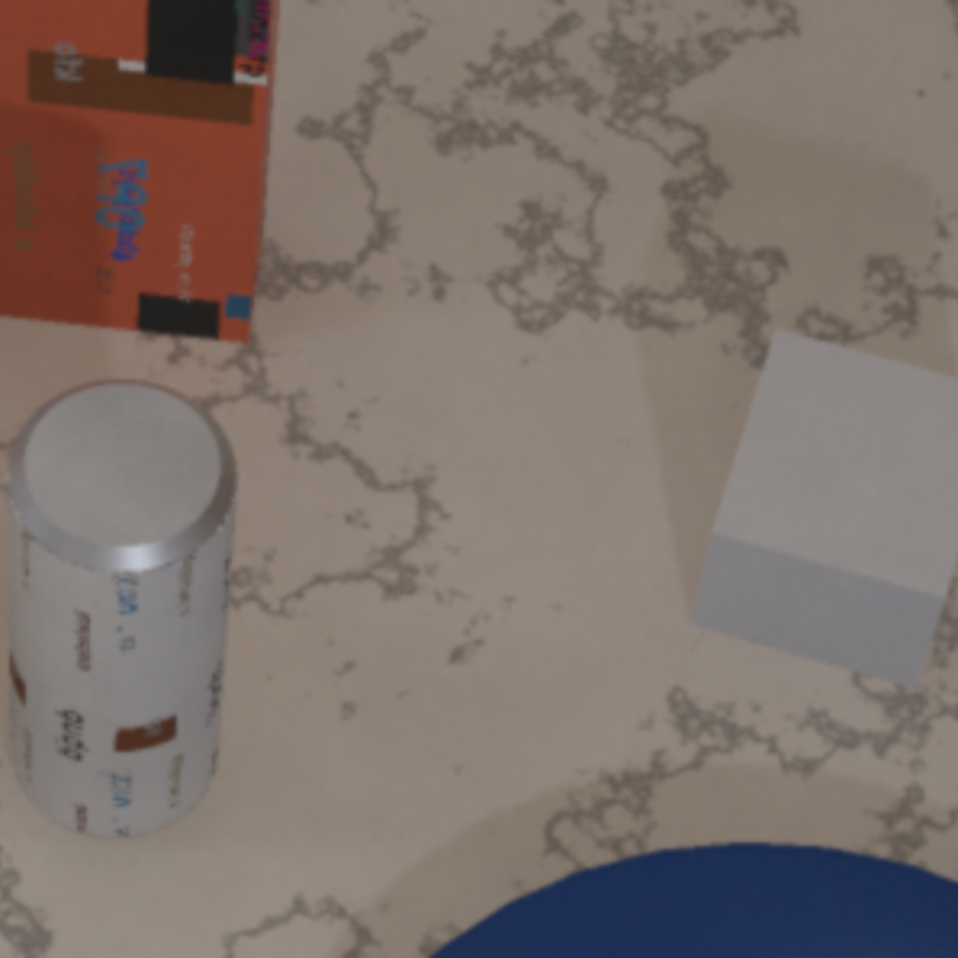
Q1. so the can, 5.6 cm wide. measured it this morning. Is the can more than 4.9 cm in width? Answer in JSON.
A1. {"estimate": true}

